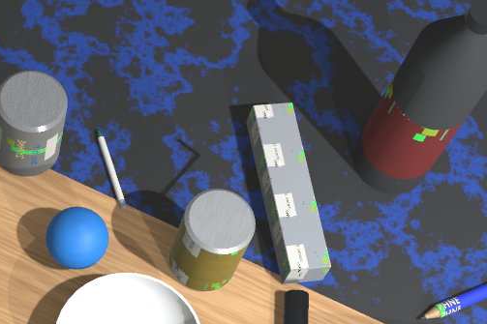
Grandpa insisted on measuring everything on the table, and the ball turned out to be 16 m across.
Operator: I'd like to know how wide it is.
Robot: That 16 m doesn't fit this picture. I'd estimate 0.06 m.
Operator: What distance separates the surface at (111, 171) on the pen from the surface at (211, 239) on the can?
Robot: Roughly 0.18 m.
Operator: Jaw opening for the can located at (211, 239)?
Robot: Roughly 0.07 m.
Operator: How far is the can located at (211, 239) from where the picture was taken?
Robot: Roughly 1.4 m.
